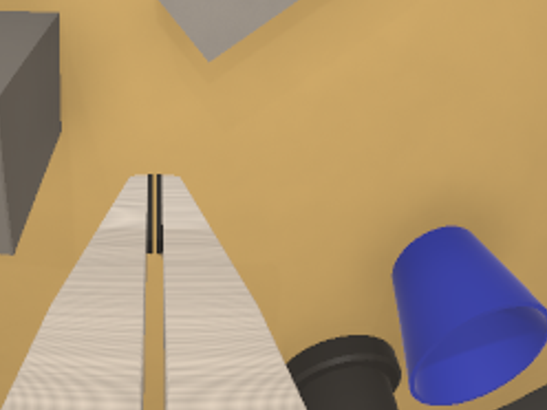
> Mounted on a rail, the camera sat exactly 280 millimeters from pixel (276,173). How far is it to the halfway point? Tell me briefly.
Going by the figure you gave, it's 140 millimeters.
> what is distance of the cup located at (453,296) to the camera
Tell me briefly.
271 millimeters.
